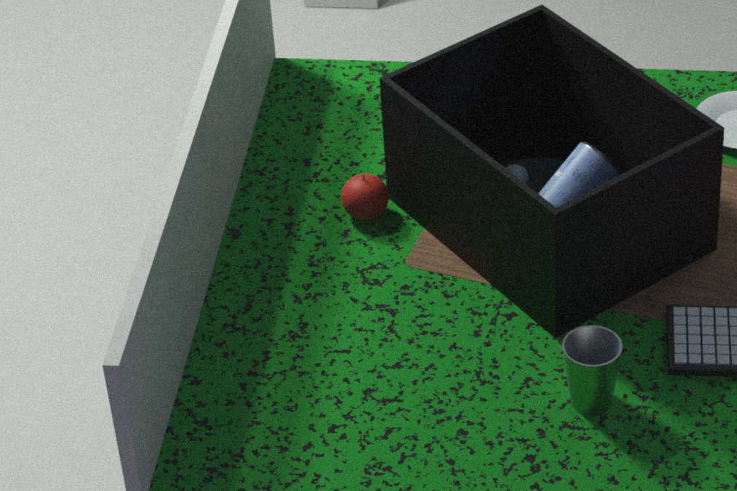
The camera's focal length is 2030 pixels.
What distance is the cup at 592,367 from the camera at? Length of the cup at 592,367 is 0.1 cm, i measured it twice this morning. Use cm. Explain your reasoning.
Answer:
0.1 cm can't be right, so I'll go by the picture.
Actual span ≈ 11.6 cm
Edge pixels: (579, 412), (596, 325)
Span in the image = sqrt((596 - 579)^2 + (412 - 325)^2) = 89 px
Depth = focal length * actual span / span in the image = 2030 * 11.6 / 89 = 264.6 cm
